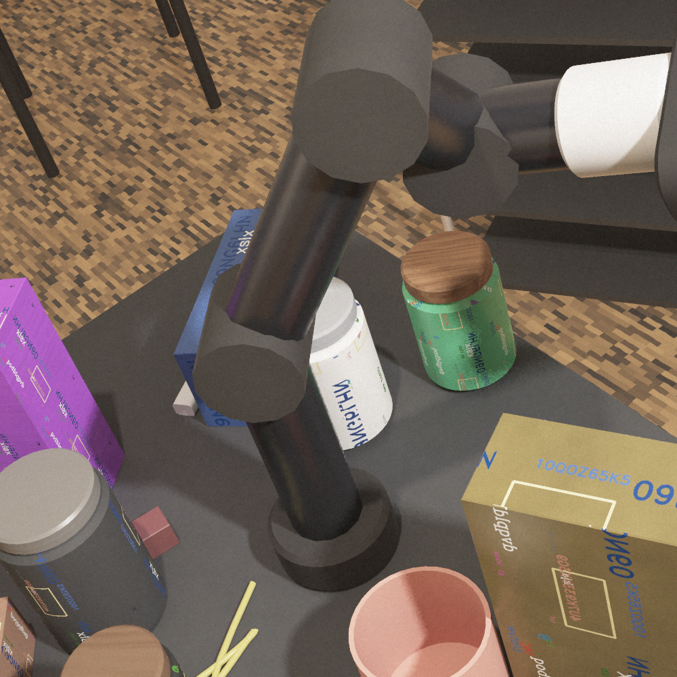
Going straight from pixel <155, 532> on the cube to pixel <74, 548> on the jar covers 4.7in.
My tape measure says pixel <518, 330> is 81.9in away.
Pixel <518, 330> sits 81.9in from the camera.
